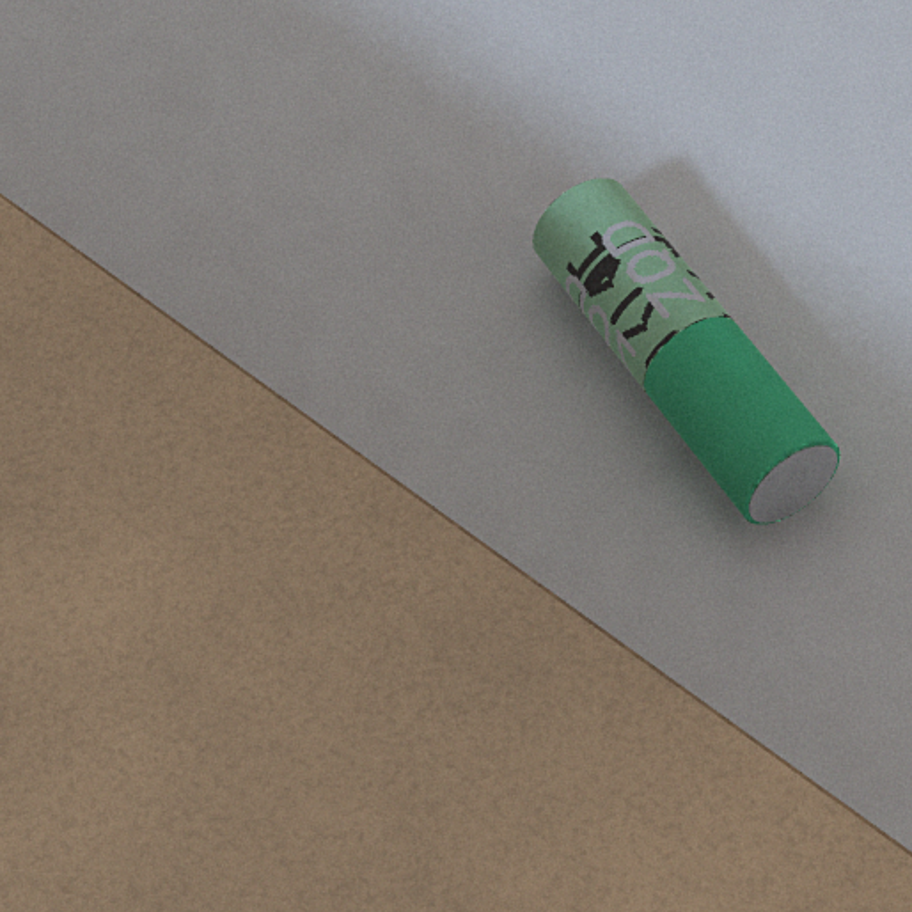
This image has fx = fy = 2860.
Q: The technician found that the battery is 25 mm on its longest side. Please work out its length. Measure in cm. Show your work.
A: True size ≈ 2.5 cm (your figure)
There's nothing to calculate: the length is 2.5 cm.
